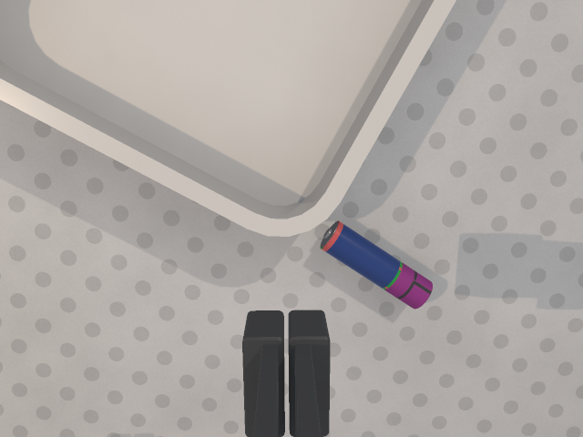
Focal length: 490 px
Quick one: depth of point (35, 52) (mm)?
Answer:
Approx. 194 millimeters.
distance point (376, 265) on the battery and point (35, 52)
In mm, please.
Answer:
Approx. 163 millimeters.
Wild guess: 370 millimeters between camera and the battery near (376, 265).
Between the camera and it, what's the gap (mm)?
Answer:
Approx. 203 millimeters.
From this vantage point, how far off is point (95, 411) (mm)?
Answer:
Approx. 230 millimeters.
